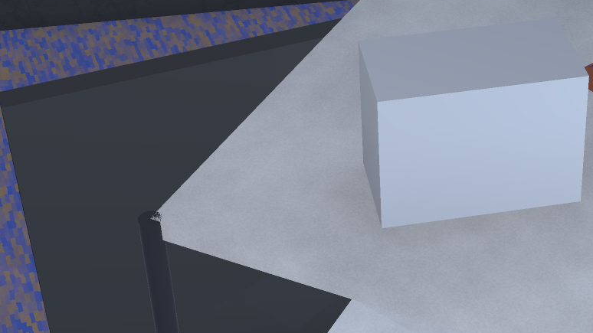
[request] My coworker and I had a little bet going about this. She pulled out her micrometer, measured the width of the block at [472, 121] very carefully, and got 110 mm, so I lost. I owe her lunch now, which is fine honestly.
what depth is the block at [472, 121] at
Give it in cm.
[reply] About 65.2 cm
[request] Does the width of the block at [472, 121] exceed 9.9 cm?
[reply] Yes
